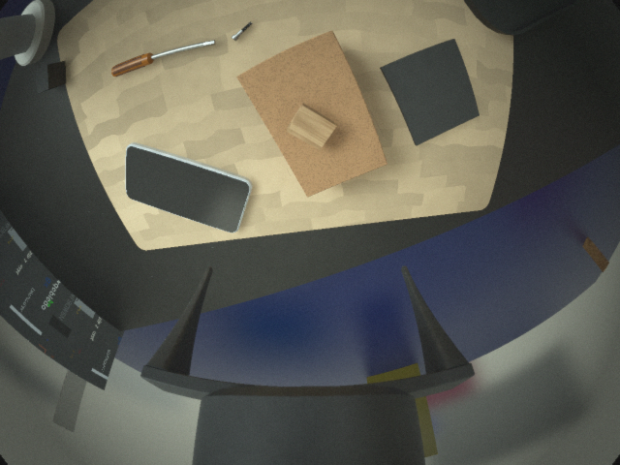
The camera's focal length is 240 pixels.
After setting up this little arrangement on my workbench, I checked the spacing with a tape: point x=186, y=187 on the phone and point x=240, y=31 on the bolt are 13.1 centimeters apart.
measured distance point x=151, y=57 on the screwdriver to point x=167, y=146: 7.6 centimeters
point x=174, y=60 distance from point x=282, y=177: 13 centimeters
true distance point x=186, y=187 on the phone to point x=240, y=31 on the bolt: 13.1 centimeters
